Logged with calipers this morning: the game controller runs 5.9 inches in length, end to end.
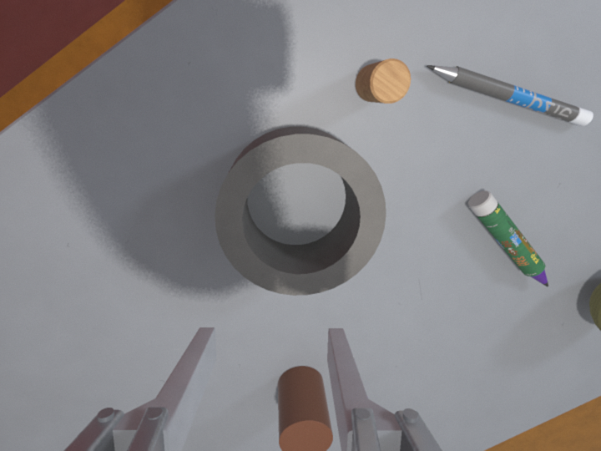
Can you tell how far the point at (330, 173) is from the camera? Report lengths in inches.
The depth is 10.1 inches.

